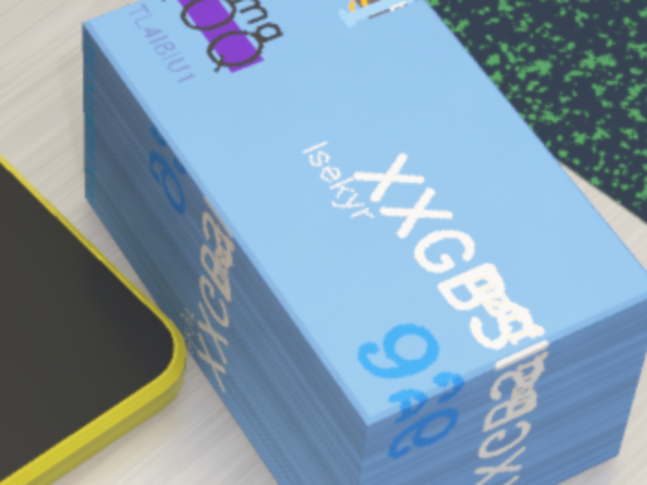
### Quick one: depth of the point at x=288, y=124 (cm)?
41.6cm

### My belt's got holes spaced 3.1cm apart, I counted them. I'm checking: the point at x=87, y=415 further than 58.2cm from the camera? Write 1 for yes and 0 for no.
0

